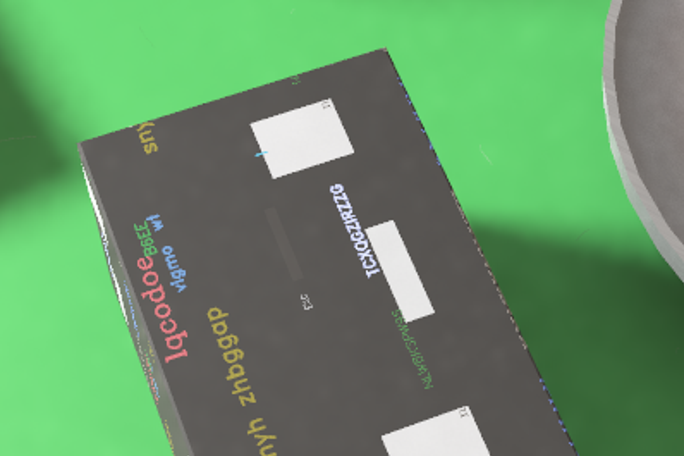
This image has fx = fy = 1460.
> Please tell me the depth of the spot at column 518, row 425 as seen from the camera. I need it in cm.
33.7 cm
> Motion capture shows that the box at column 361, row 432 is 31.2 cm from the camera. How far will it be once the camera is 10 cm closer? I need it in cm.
21.2 cm
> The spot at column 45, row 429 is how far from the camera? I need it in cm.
39.2 cm
